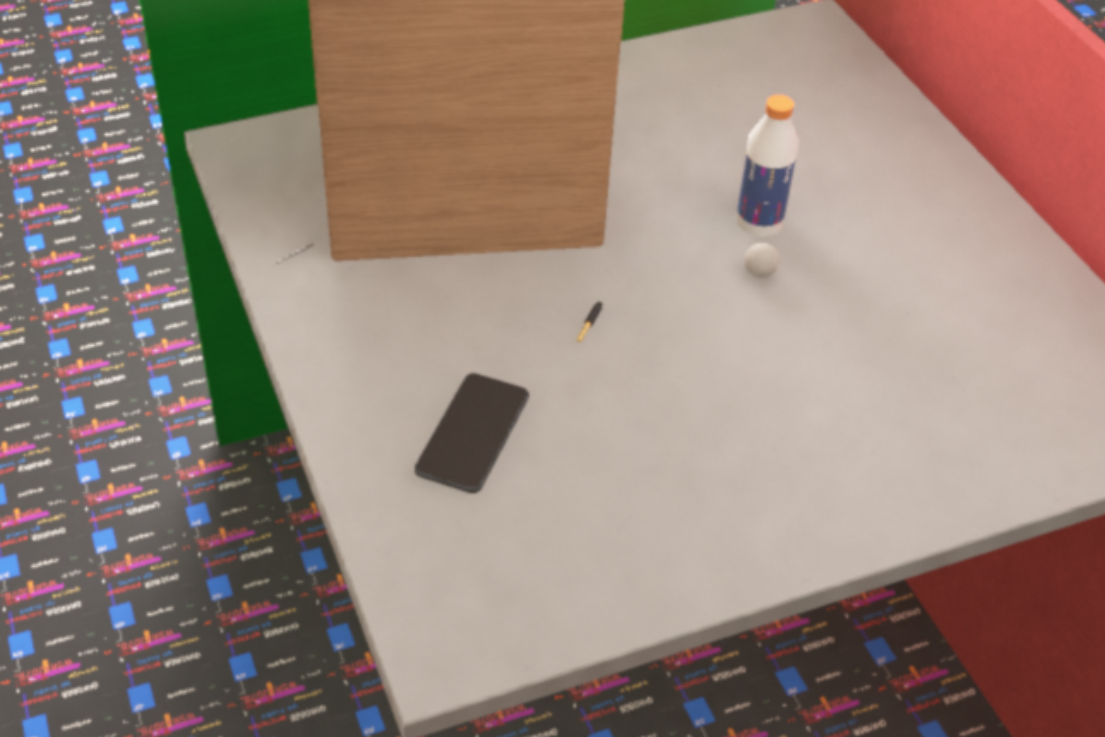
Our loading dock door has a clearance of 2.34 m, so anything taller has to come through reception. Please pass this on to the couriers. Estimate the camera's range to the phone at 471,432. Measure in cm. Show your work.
Actual size ≈ 7.3 cm
Opposite edges: (442, 416), (503, 448)
Size in the image = √((503 − 442)² + (448 − 416)²) = 69 px
Focal length ≈ 1510 px
Depth = focal length × actual size / size in the image = 1510 × 7.3 / 69 = 159.8 cm
